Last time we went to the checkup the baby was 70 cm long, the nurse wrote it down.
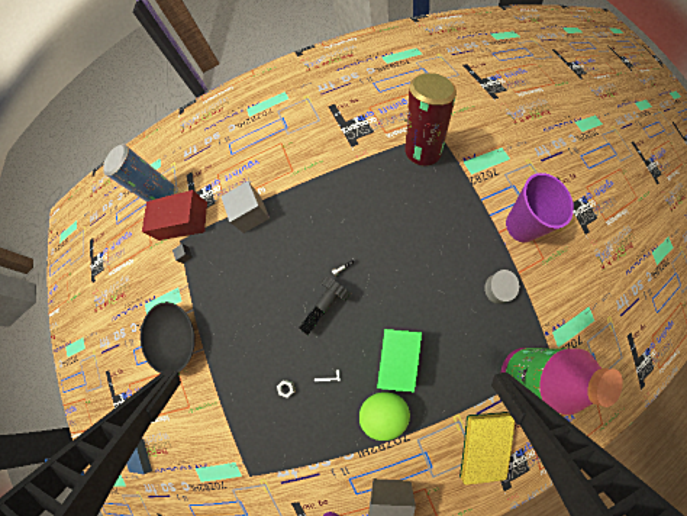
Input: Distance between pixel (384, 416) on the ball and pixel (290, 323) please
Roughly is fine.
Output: roughly 16 cm
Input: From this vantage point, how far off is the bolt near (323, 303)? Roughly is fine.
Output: Its depth is about 35 cm.
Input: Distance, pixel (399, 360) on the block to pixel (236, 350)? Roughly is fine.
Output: I get 21 cm.
